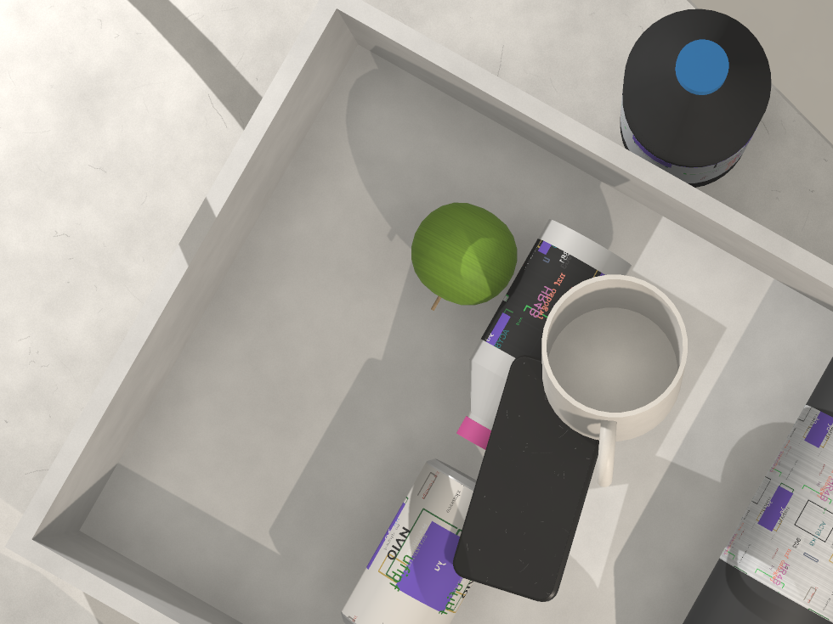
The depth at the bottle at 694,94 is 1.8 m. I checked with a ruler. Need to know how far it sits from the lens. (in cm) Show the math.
Depth: about 180.0 cm (your figure)
So the depth is 180.0 cm.
